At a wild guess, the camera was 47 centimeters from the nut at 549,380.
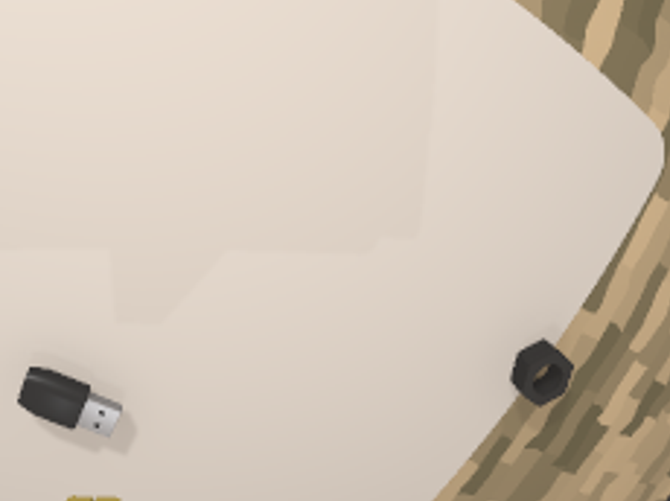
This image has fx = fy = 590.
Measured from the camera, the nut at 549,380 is 20.4 centimeters away.
